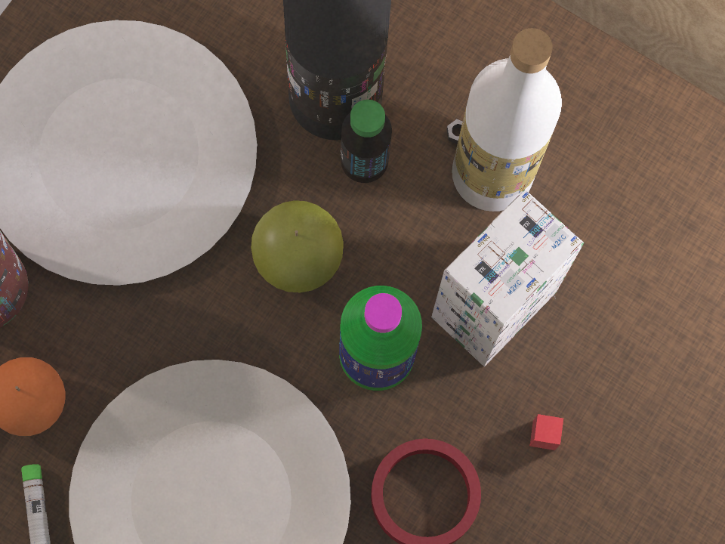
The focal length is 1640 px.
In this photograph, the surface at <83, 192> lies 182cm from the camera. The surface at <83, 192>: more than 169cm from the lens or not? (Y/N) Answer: Y
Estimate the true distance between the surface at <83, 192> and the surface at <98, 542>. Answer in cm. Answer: Approximately 39cm
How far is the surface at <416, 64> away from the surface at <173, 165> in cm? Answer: Approximately 30cm
